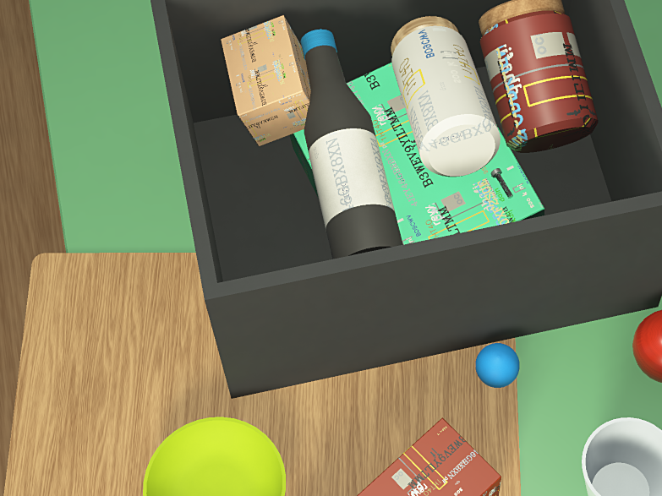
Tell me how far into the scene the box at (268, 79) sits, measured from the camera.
about 1.4 metres

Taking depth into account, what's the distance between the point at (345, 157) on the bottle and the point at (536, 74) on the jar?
about 0.2 metres

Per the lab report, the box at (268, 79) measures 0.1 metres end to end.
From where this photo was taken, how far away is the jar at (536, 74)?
about 1.4 metres

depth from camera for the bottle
about 1.4 metres

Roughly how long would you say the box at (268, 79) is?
0.1 metres

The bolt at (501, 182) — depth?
about 1.4 metres

